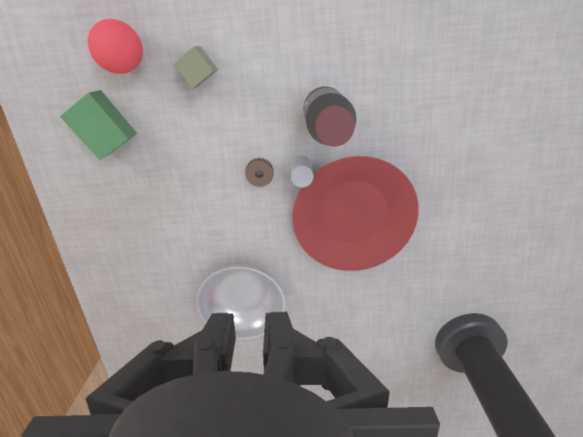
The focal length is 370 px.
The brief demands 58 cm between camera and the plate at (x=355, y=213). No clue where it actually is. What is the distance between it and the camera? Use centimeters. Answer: 42.7
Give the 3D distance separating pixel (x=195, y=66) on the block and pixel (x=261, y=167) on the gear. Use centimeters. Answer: 11.6
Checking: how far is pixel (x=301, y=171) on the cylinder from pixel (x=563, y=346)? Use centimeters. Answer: 45.7
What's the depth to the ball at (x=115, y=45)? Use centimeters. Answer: 31.7
